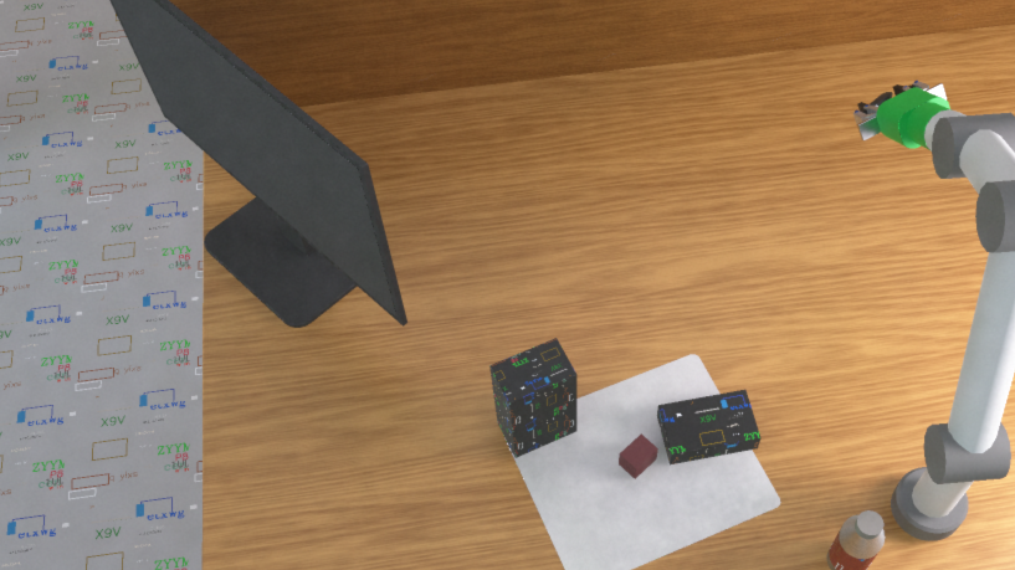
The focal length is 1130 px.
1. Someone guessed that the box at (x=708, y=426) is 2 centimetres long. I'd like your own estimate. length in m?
0.12
